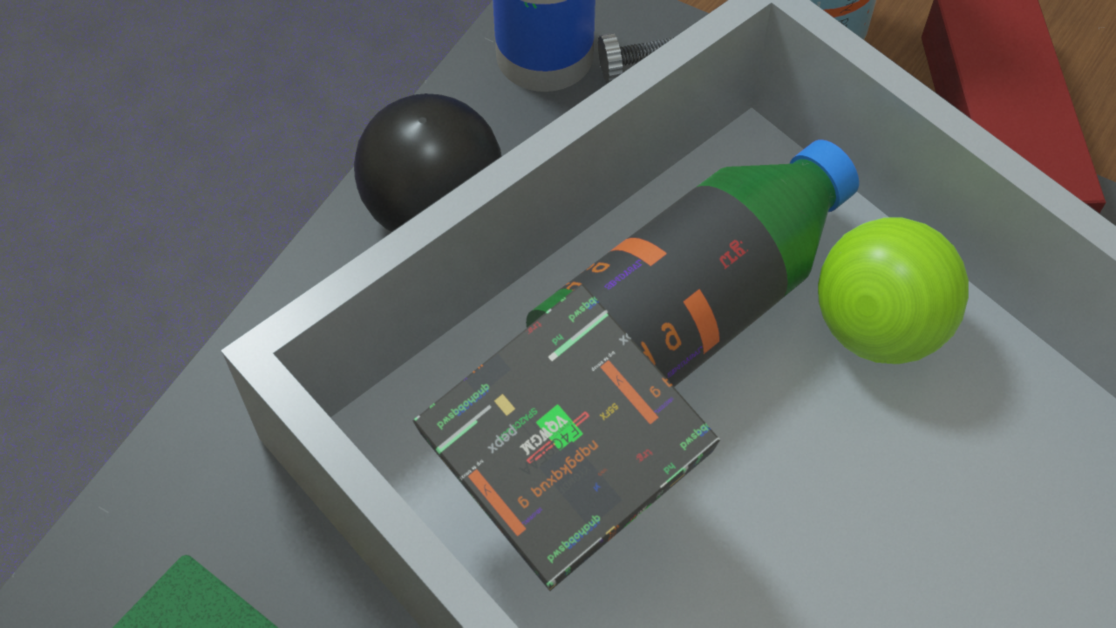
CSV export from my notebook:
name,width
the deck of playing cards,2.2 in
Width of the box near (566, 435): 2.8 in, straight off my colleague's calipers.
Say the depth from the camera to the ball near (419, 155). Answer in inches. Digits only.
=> 19.6
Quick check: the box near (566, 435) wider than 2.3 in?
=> Yep
